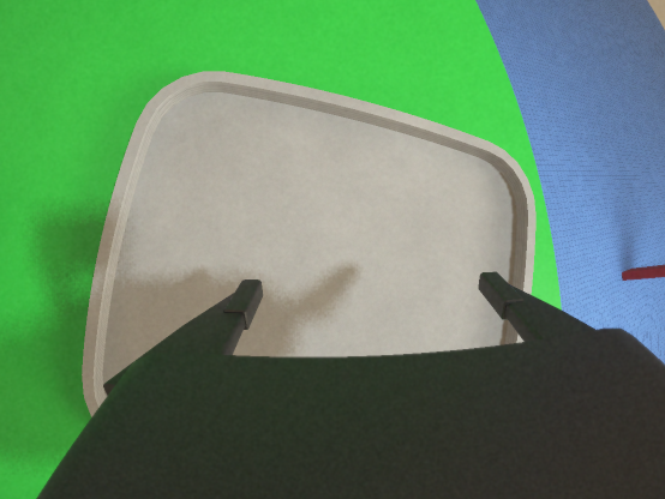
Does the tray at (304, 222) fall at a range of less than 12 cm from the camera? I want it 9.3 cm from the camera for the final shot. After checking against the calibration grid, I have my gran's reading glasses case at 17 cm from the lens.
no

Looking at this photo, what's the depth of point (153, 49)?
19 cm

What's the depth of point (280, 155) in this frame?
19.6 cm

